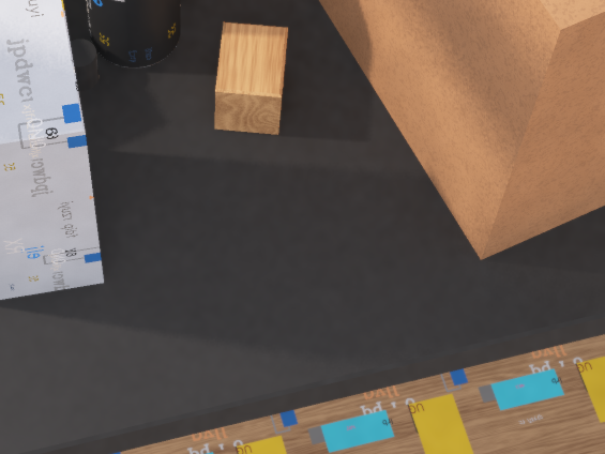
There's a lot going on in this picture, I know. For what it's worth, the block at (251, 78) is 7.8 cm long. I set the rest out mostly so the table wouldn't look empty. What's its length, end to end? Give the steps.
Physical span = 7.8 cm (your figure)
There's nothing to calculate: the length is 7.8 cm.
